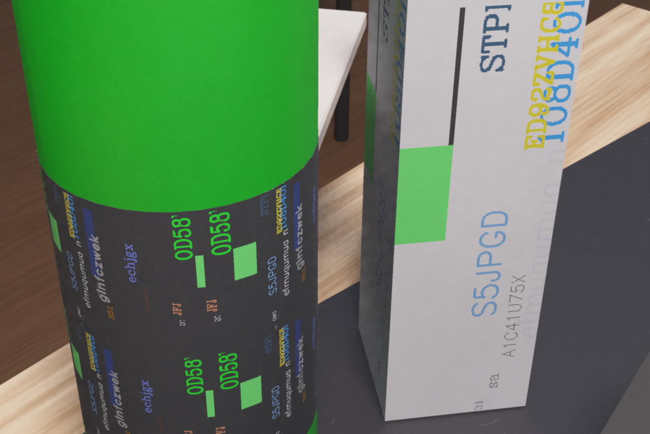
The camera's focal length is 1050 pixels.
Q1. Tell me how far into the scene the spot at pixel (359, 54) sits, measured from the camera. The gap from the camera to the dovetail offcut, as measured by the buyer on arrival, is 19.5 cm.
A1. I'd estimate 233.1 cm.

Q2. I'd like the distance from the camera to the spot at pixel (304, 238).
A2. The depth is 33.3 cm.

